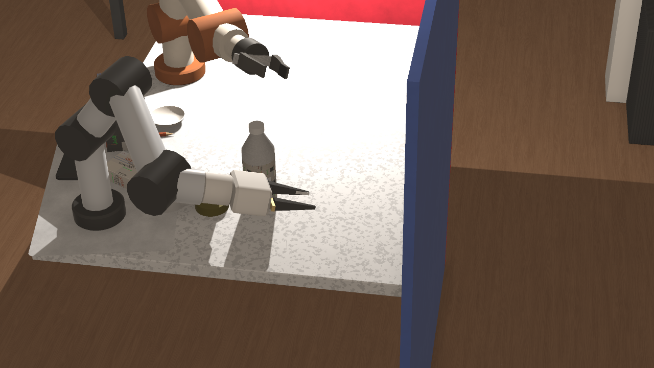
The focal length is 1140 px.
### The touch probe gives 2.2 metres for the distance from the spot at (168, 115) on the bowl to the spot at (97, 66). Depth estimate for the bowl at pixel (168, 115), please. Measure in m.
3.04 metres

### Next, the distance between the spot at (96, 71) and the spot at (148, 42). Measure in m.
0.33 metres

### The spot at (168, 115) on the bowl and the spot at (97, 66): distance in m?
2.2 metres

